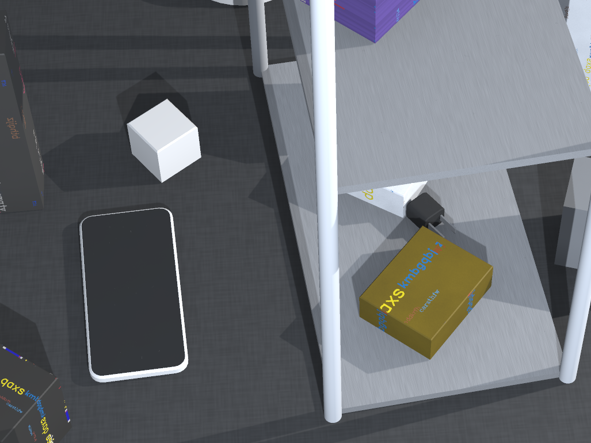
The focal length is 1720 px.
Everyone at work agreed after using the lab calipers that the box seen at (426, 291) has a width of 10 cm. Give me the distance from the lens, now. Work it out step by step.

Real size ≈ 10.0 cm (given)
Edge pixels: (389, 334), (461, 248)
Apparent size = √((461 − 389)² + (334 − 248)²) = 112 px
Distance from the camera = focal length × real size ÷ apparent size = 1720 × 10.0 ÷ 112 = 153.6 cm
